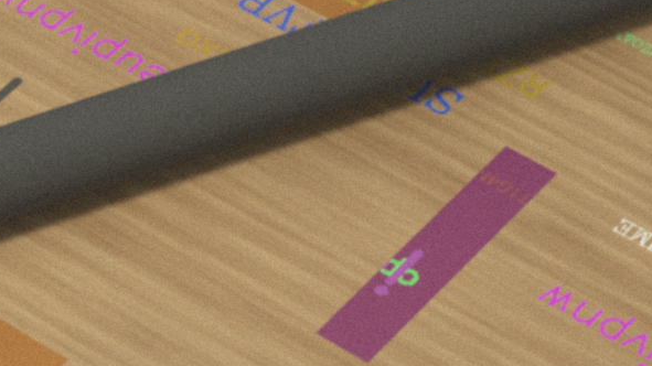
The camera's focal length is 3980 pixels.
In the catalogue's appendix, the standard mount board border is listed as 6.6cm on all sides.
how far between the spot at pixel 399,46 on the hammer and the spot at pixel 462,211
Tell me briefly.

Roughly 4.9cm in a straight line.

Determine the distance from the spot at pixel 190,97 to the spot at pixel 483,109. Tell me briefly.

About 8.6cm apart.

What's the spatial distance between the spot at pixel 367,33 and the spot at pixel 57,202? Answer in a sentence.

It comes to 9.7cm.

